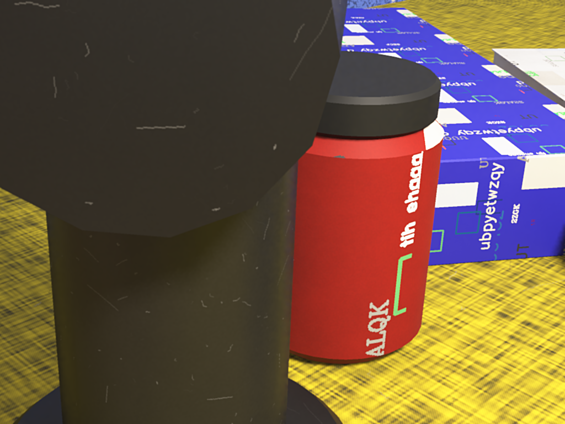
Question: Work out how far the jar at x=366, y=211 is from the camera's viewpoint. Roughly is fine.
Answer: 31 centimeters

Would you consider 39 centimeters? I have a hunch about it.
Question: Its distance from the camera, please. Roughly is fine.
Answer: 31 centimeters

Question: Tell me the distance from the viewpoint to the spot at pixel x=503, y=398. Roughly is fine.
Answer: 33 centimeters

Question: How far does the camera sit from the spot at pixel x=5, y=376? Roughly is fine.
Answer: 33 centimeters

